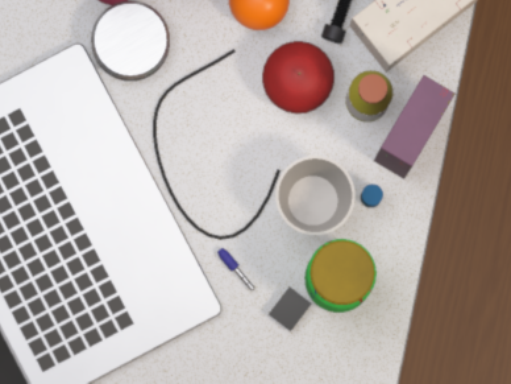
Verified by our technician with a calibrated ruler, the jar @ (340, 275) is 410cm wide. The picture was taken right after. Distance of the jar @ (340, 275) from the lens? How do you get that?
410cm can't be right, so I'll go by the picture.
Actual size ≈ 7.8 cm
Edges: (314, 301), (365, 250)
Size in the image = sqrt((365 - 314)^2 + (301 - 250)^2) = 72 px
Focal length ≈ 5100 px
Depth = focal length * actual size / size in the image = 5100 * 7.8 / 72 = 552.5 cm
